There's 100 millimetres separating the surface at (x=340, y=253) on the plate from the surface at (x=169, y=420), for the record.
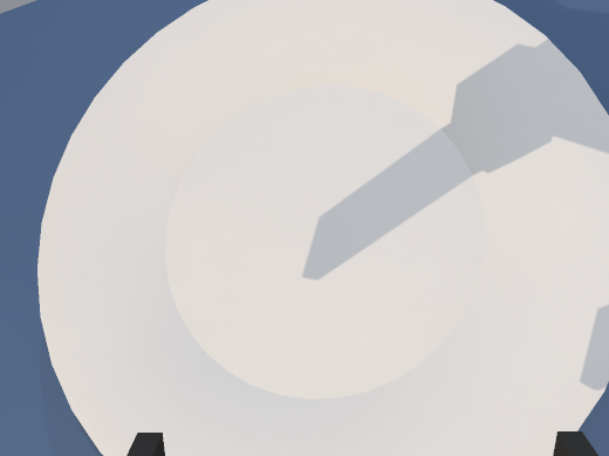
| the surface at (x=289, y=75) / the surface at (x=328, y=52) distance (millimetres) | 21 |
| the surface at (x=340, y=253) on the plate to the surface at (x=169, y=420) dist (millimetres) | 100 |
